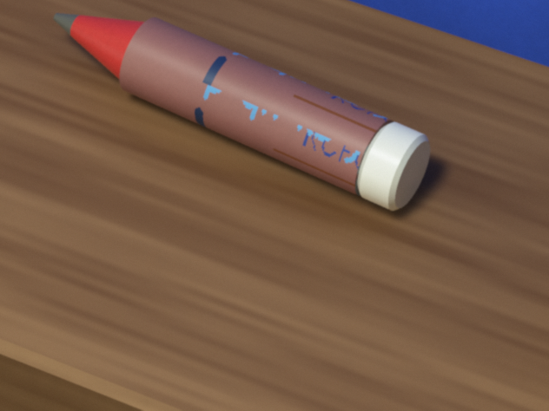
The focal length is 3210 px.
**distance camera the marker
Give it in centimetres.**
64.7 centimetres

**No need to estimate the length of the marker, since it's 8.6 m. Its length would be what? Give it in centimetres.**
About 8.6 centimetres, going by the photo. Is 8.6 m a typo?

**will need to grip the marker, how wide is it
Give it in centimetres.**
1.6 centimetres

